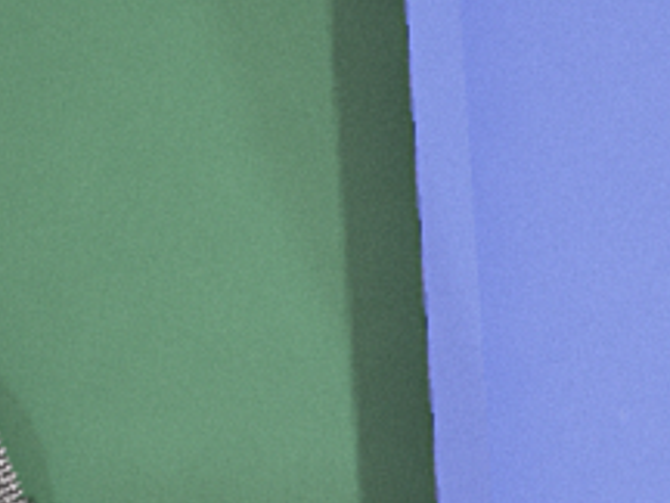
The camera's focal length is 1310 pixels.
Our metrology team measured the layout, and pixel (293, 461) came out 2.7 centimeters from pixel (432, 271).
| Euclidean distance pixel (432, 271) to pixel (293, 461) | 2.7 centimeters |
